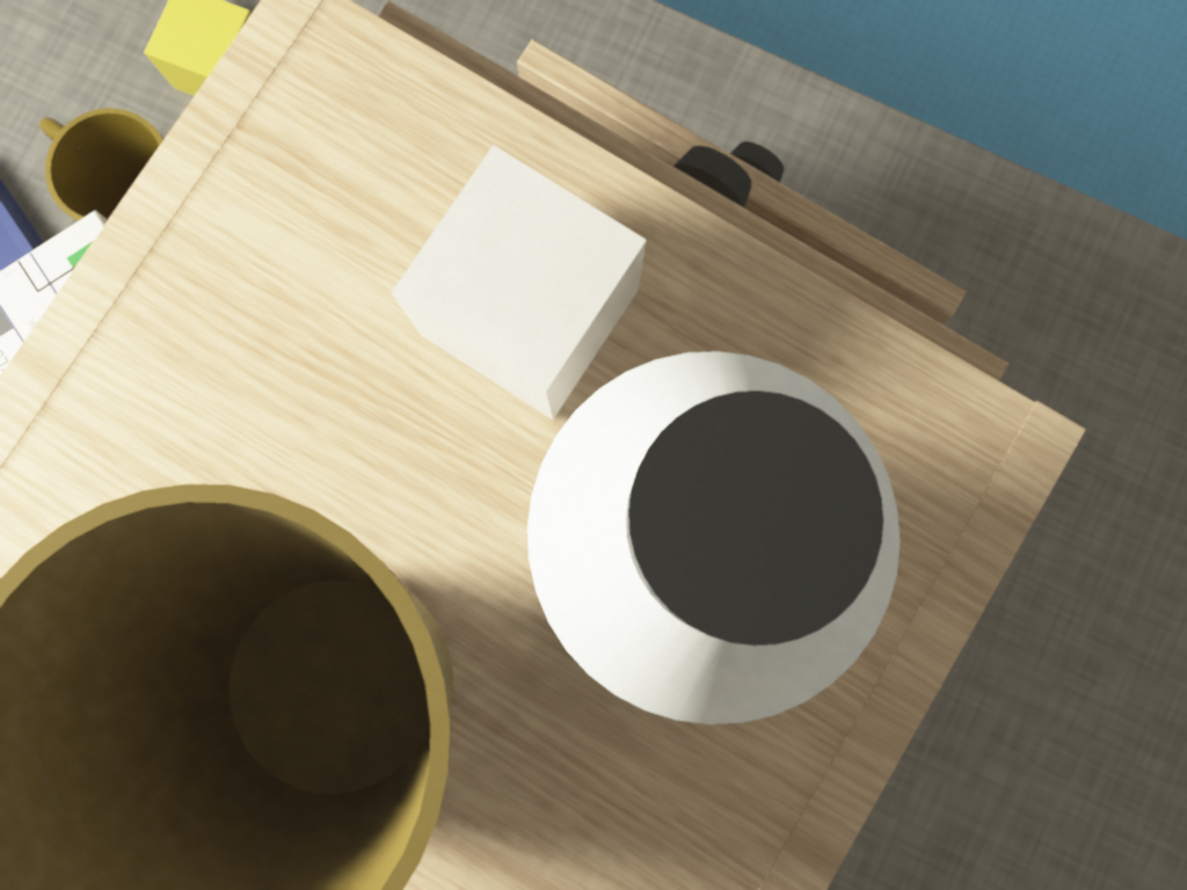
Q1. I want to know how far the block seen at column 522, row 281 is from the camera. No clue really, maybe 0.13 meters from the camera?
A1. About 0.24 meters

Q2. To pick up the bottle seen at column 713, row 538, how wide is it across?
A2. About 0.058 meters

